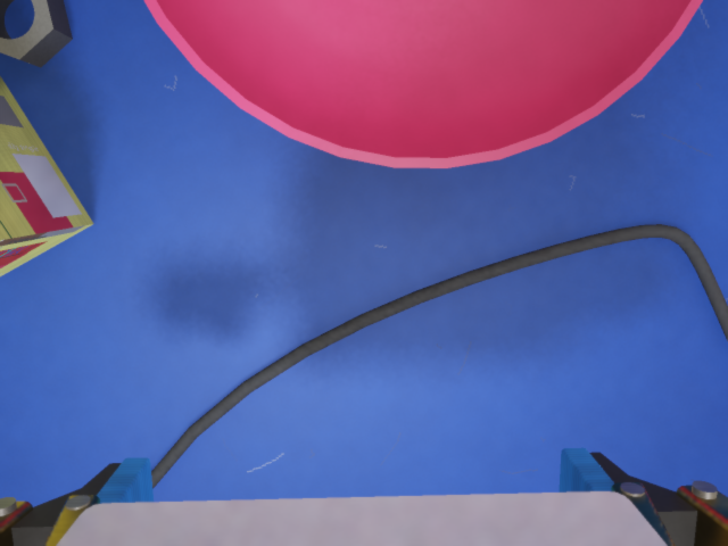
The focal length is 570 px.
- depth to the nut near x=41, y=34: 18 centimeters.
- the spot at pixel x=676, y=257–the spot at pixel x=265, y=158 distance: 16 centimeters.
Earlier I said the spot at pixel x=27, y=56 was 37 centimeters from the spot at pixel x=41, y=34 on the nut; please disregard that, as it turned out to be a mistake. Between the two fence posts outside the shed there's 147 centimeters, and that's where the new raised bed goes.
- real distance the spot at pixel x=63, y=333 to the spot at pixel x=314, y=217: 10 centimeters.
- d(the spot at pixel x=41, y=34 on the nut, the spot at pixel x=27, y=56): 1 centimeter.
